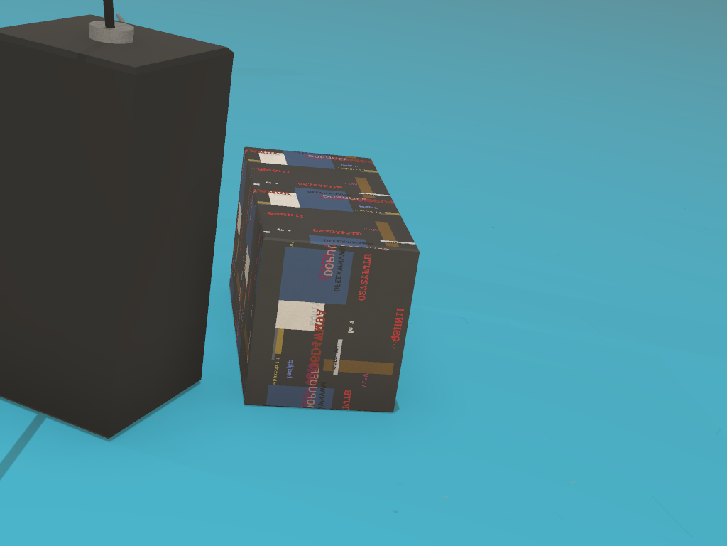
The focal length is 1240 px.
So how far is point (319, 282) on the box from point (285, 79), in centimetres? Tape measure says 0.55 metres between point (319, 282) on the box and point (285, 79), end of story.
I get 55 cm.

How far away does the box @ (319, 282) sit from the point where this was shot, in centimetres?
It's 44.5 cm away.

